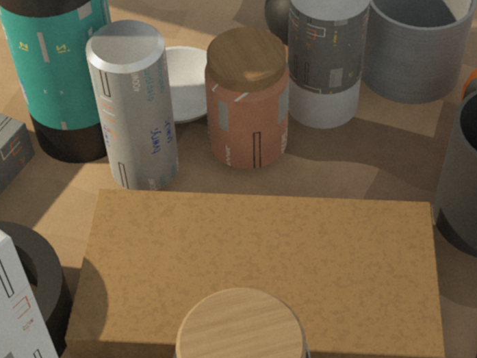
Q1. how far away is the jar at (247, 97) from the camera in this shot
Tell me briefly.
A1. 60.2 cm.

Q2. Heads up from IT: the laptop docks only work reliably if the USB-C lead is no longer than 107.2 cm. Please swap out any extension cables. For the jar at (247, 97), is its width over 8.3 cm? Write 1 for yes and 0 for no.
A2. 0

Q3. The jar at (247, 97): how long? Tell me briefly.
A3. I make the jar at (247, 97) about 11 cm.

